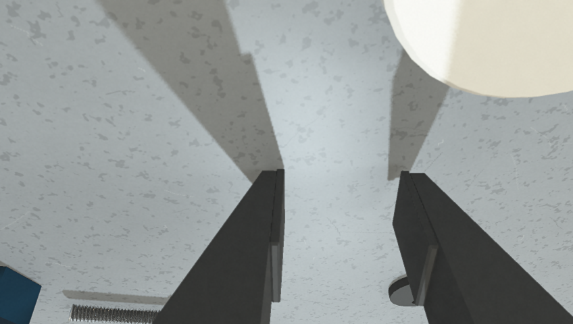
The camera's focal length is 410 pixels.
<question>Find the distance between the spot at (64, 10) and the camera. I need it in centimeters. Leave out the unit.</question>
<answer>6.3</answer>
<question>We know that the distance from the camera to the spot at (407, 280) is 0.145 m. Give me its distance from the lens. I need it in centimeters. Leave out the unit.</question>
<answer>14.5</answer>
